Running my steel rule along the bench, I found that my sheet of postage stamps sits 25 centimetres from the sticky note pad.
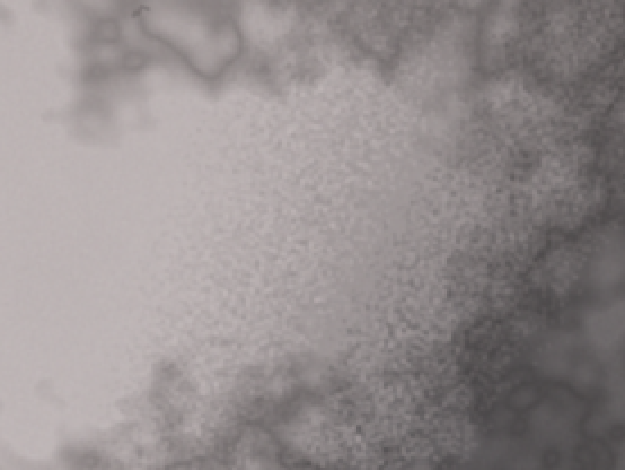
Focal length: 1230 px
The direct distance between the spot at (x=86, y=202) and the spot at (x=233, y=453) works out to 4.6 centimetres.
